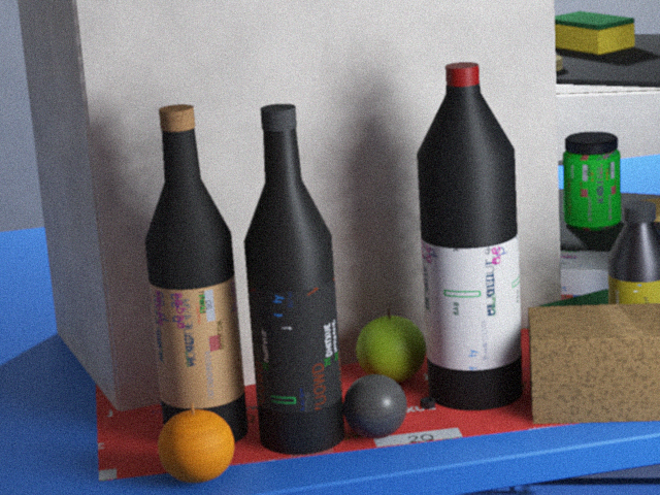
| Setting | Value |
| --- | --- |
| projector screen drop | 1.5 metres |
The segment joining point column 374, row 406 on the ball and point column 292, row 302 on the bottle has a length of 0.12 metres.
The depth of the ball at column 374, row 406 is 1.44 metres.
